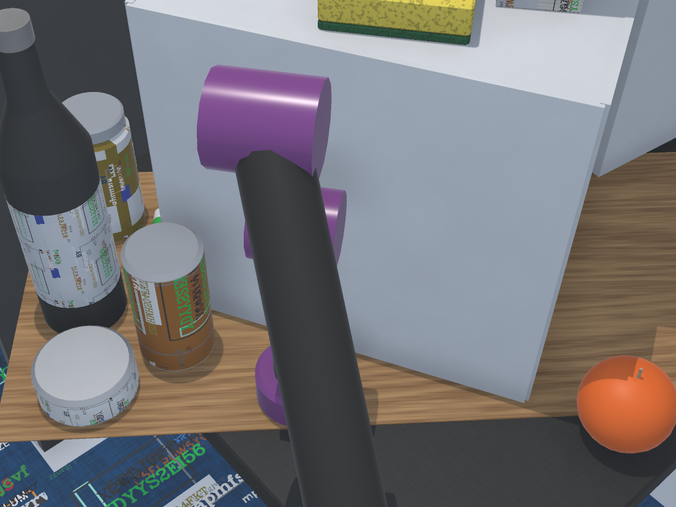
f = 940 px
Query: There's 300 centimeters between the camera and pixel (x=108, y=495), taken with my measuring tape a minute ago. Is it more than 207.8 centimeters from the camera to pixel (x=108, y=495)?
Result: Yep
